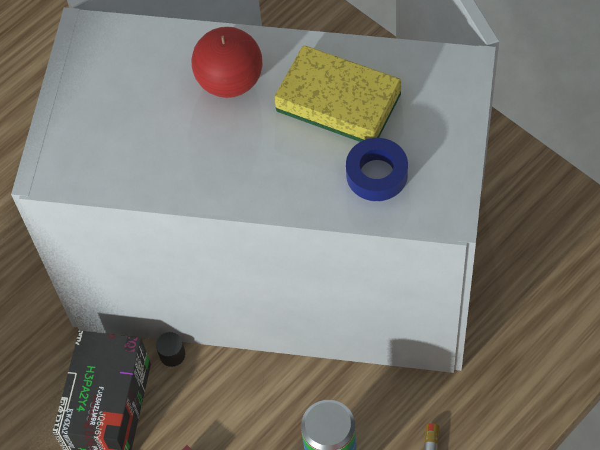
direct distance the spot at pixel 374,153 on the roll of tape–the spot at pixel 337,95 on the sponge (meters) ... 0.07
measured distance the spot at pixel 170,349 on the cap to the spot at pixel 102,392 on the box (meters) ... 0.1
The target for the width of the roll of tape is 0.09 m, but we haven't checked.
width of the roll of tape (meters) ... 0.06
